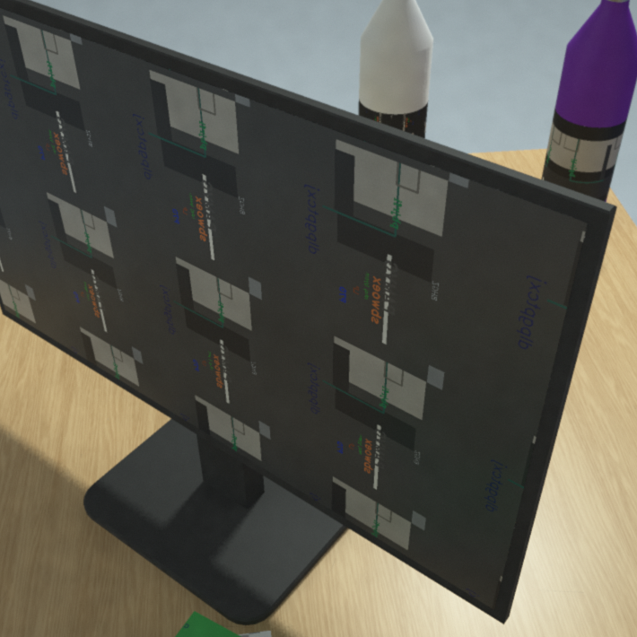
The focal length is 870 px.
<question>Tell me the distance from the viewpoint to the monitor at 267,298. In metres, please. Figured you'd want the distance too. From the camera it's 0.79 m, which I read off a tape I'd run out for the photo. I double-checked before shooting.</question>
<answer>0.79 m</answer>
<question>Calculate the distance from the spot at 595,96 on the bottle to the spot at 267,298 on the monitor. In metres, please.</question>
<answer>about 0.829 m</answer>
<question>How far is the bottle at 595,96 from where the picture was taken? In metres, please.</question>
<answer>about 1.375 m</answer>
